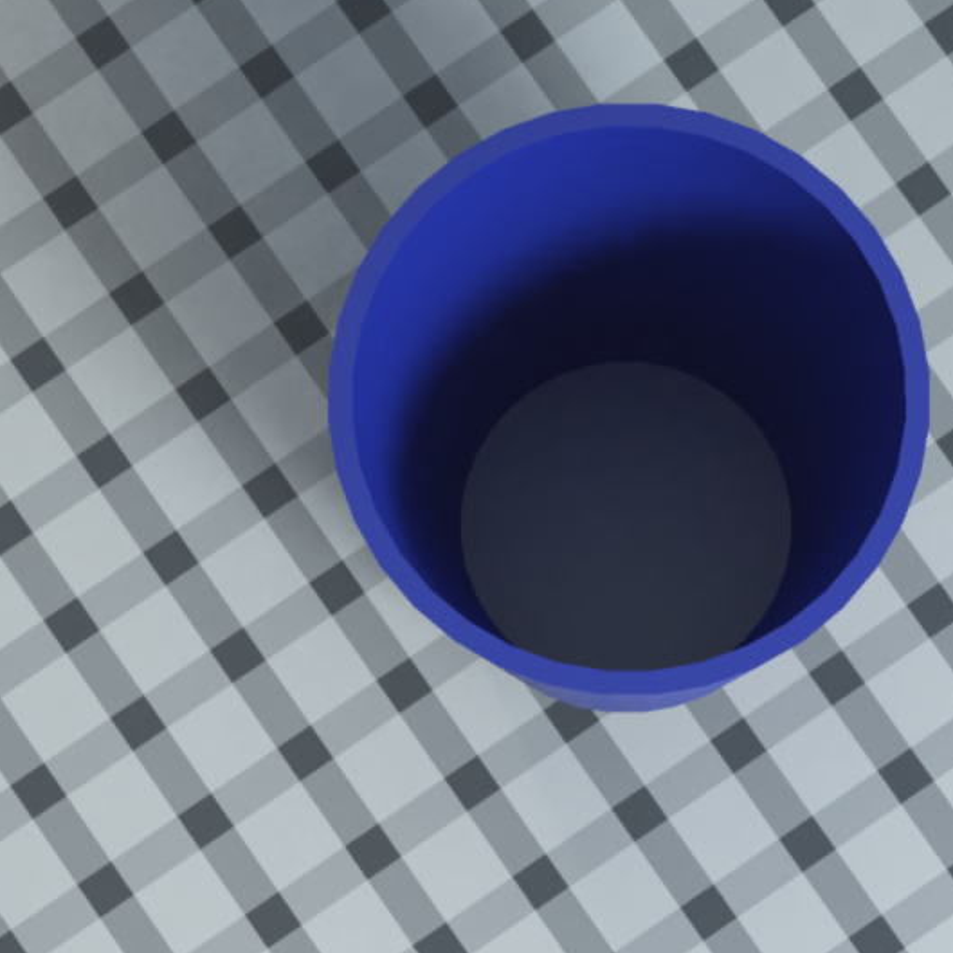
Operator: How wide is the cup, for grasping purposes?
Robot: Approximately 7.5 centimeters
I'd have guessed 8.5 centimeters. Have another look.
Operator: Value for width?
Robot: Approximately 7.5 centimeters
